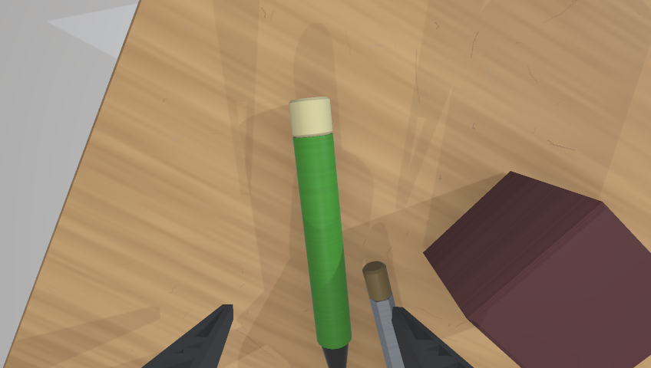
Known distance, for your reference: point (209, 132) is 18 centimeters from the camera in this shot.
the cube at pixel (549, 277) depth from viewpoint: 12.5 centimeters.
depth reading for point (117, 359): 21.2 centimeters.
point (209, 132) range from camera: 18 centimeters.
